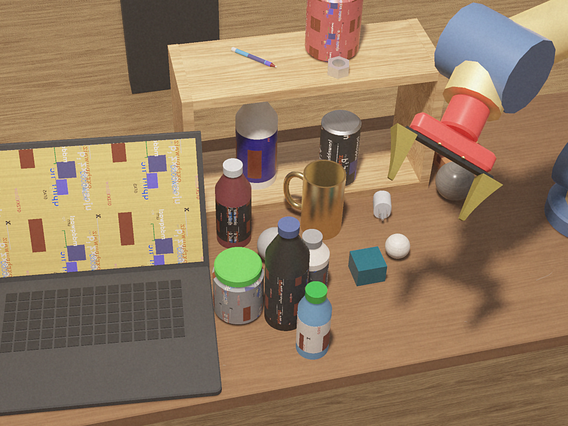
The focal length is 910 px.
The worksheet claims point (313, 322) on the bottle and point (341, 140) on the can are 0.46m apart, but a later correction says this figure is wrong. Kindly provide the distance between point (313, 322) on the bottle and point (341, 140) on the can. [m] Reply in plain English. A straight line from point (313, 322) on the bottle to point (341, 140) on the can would be 0.35m long.
